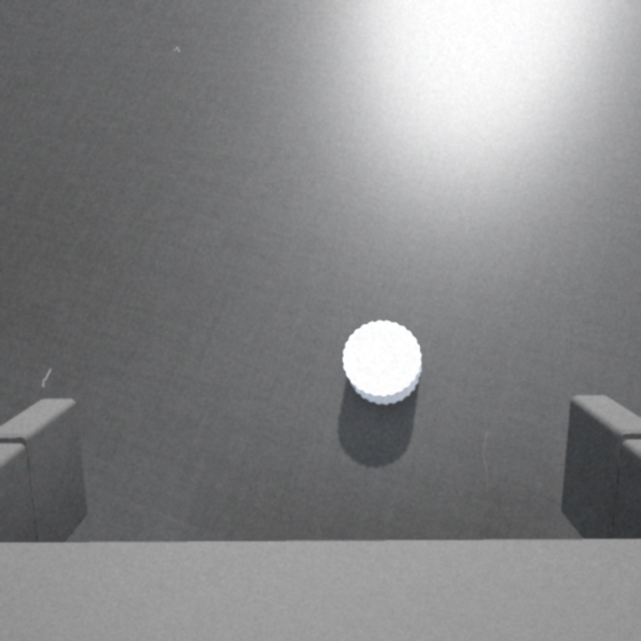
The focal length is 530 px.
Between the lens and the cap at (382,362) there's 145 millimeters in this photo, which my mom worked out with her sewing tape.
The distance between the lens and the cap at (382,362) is 145 millimeters.
